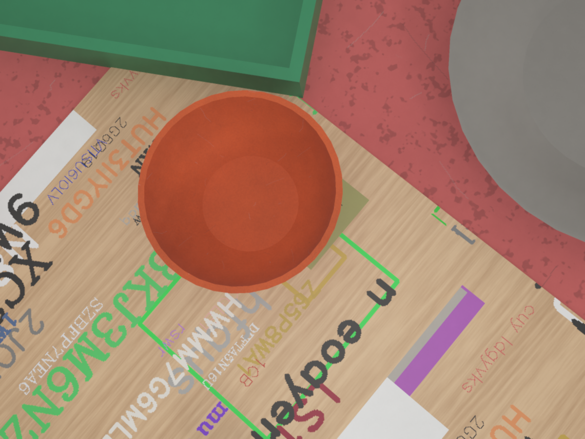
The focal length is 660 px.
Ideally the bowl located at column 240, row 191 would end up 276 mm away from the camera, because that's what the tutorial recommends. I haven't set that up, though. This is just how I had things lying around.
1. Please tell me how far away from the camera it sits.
328 mm
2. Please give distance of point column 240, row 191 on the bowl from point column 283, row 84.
57 mm
